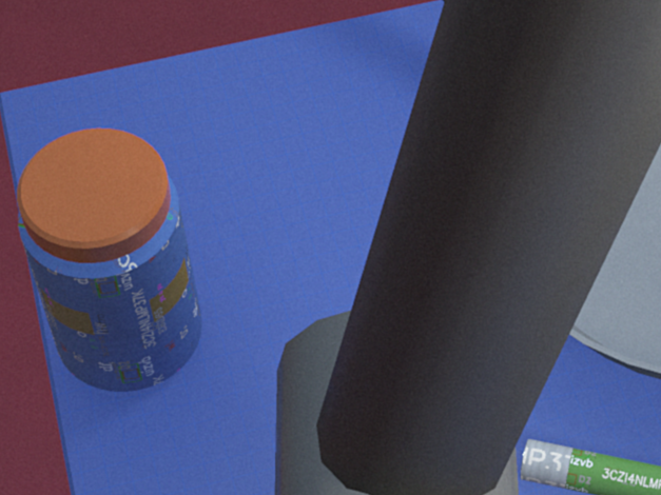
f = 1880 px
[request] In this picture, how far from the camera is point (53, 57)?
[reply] About 1.945 m
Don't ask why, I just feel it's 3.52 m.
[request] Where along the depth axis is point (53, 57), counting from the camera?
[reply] About 1.945 m
